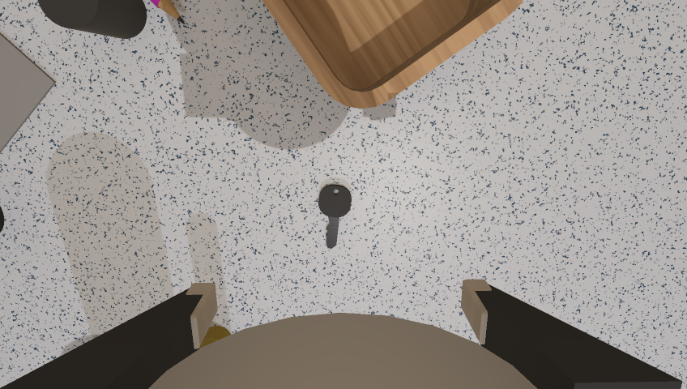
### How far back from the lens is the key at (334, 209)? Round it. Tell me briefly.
11 inches from the camera.

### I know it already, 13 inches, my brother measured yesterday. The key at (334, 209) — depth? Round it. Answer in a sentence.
It's 13 inches away.

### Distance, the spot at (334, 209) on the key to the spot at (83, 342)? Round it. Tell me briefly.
10 inches

